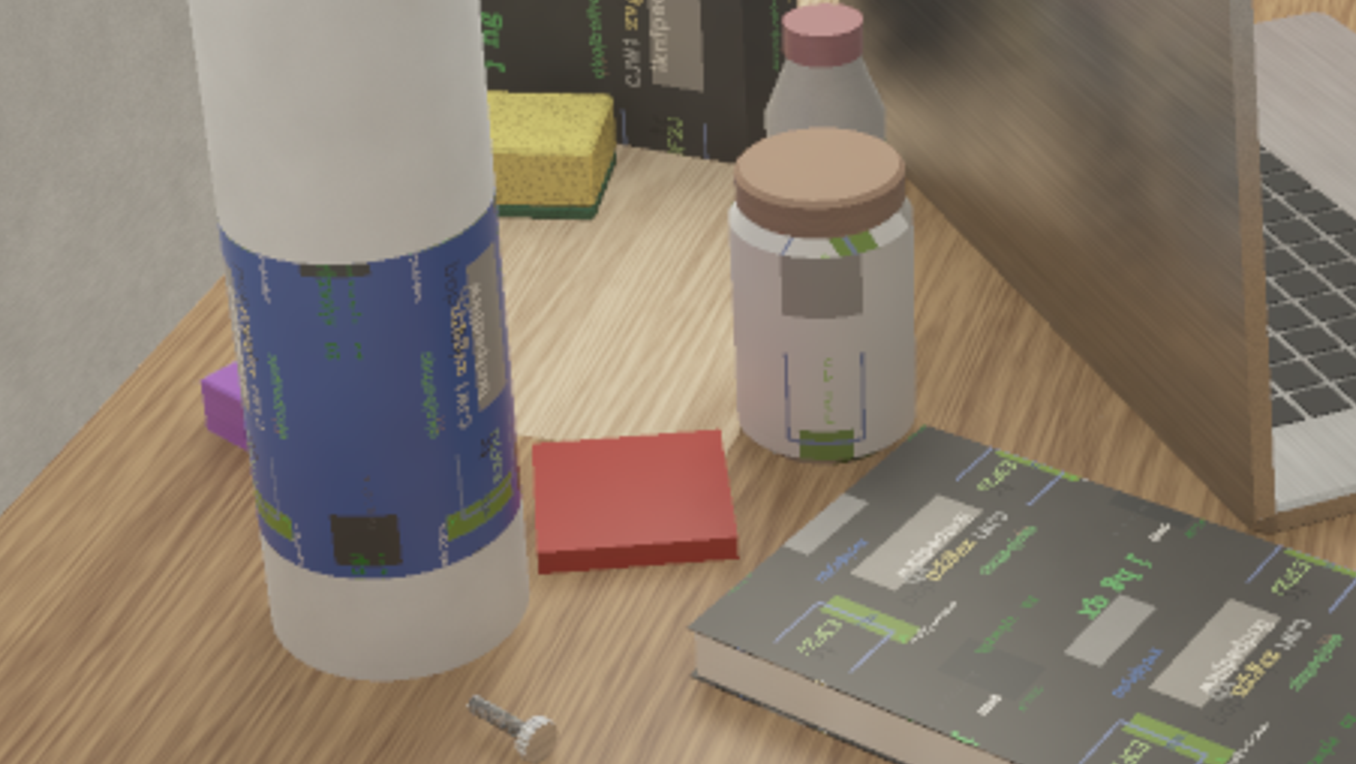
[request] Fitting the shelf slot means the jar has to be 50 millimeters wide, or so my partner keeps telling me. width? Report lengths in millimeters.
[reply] 63 millimeters, roughly.
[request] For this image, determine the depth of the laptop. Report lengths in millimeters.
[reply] It's roughly 954 millimeters from the lens.
